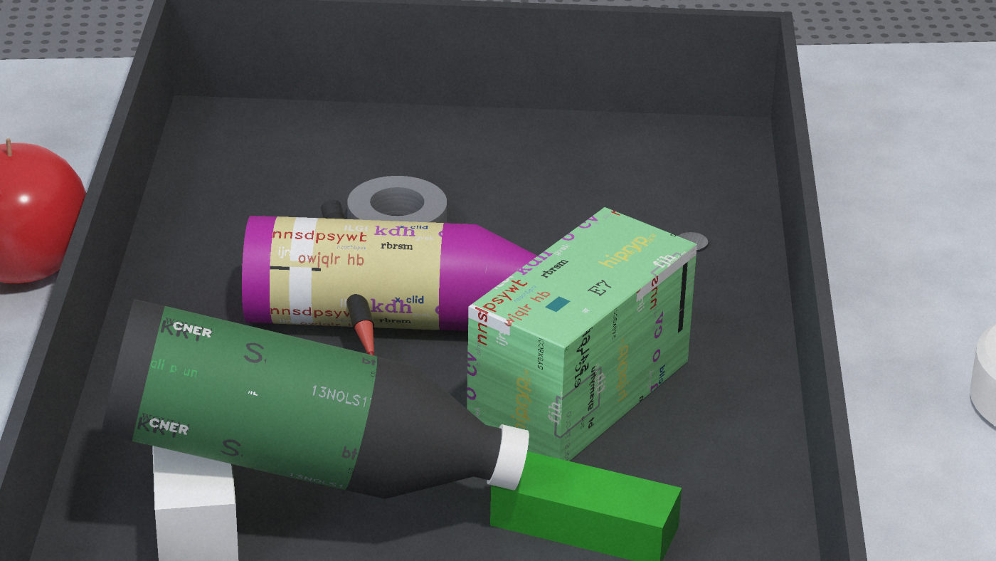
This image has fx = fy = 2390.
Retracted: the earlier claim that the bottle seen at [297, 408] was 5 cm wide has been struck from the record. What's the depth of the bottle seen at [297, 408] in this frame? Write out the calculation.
Real span: about 6.5 cm
Edges: (304, 480), (336, 347)
Span in pixels = sqrt((336 - 304)^2 + (480 - 347)^2) = 137 px
Distance from the camera = focal length * real span / span in pixels = 2390 * 6.5 / 137 = 113.4 cm
